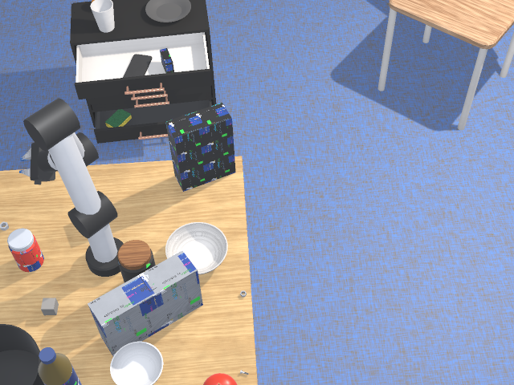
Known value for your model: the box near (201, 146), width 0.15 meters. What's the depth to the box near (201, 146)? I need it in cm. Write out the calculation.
Real span ≈ 15.0 cm (from the question)
Edges: (172, 157), (233, 136)
Span in the image = sqrt((233 - 172)^2 + (157 - 136)^2) = 65 px
Focal length ≈ 740 px
Depth = focal length * real span / span in the image = 740 * 15.0 / 65 = 170.8 cm
